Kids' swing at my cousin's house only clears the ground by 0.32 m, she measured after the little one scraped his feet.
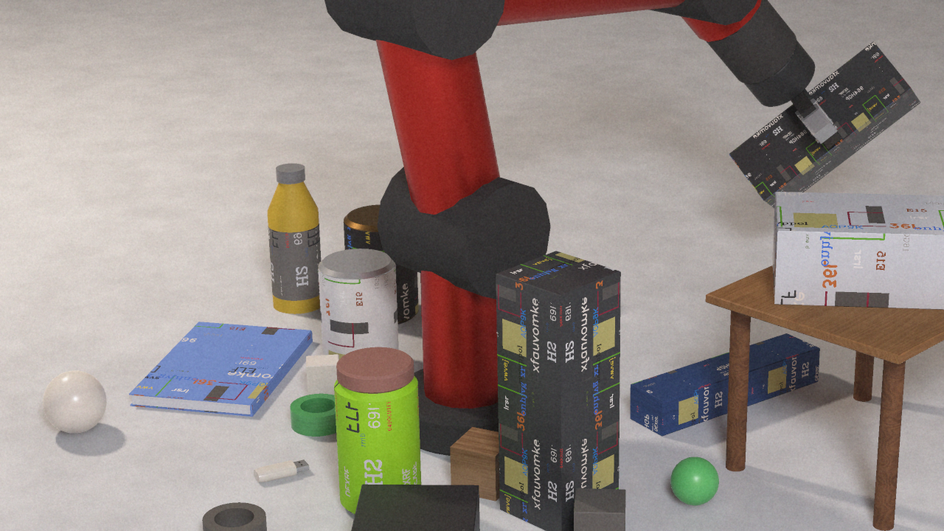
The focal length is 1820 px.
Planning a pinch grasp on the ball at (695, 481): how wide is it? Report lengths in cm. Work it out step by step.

Distance ≈ 148.7 cm
Edge pixels: (670, 480), (718, 480)
Size in pixels = 718 − 670 = 48 px
True size = distance × size in pixels / focal length = 148.7 × 48 / 1820 = 3.9 cm
